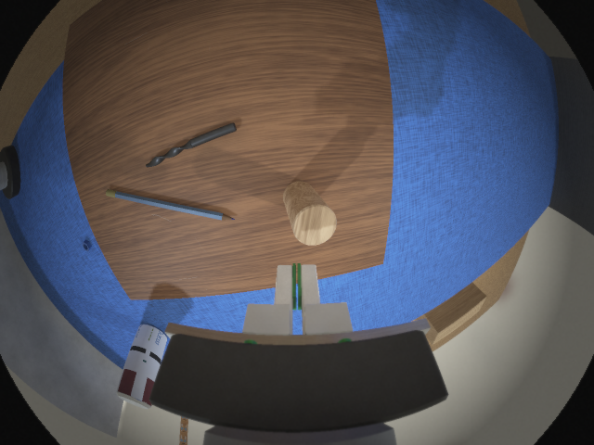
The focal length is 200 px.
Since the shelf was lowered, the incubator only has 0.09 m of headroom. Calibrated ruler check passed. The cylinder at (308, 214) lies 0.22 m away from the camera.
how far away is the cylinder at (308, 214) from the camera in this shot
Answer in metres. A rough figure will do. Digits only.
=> 0.22
